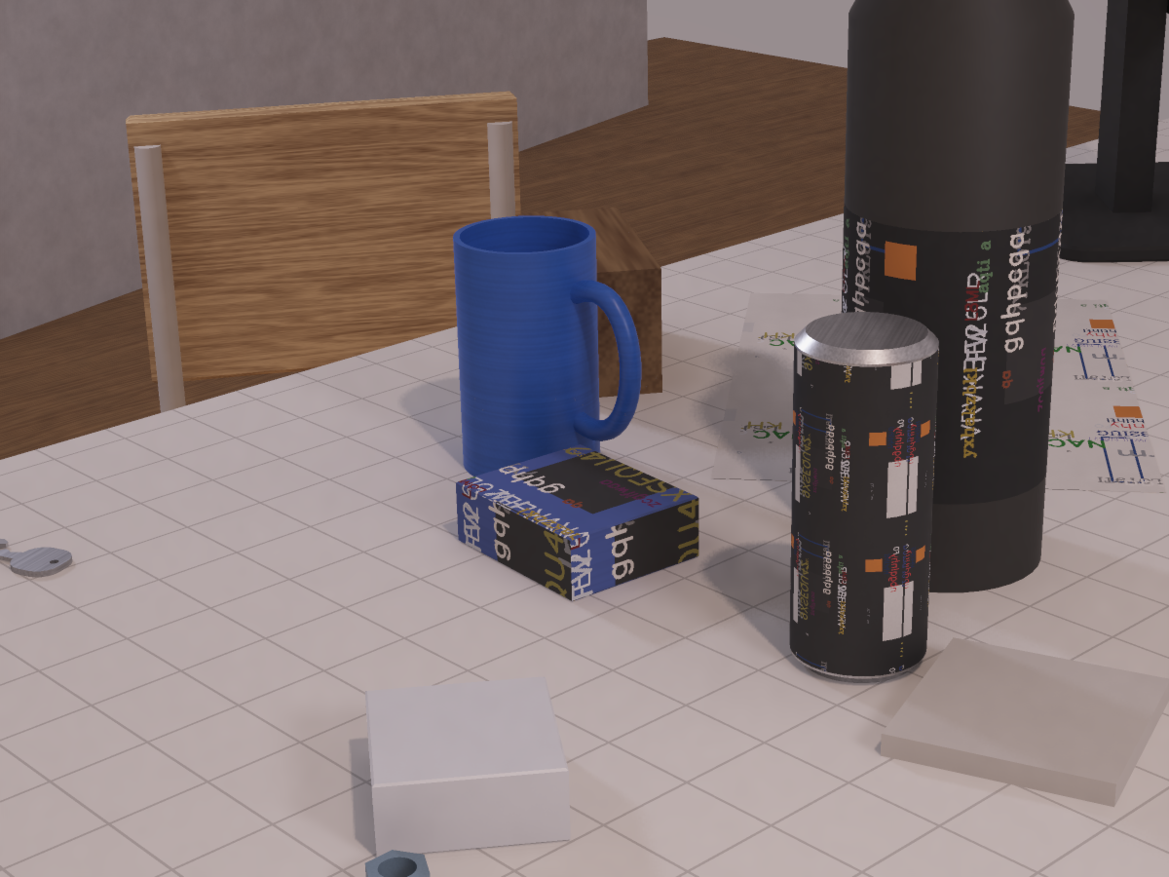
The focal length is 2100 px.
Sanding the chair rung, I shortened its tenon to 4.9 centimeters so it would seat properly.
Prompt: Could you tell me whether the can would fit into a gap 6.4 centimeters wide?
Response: Yes

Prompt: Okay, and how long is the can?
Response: Around 14 centimeters, longest side.

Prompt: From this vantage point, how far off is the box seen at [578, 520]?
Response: Depth: 88.1 centimeters.

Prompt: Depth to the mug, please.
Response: It's 96.7 centimeters away.

